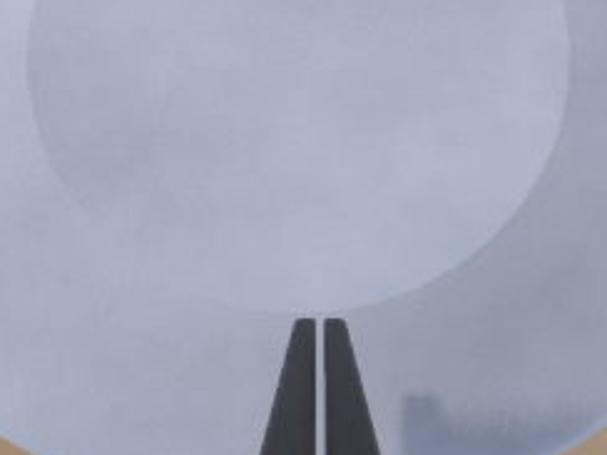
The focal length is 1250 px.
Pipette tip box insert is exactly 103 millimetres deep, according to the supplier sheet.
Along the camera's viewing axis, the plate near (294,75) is 256 millimetres out.
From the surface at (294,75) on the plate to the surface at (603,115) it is 64 millimetres.
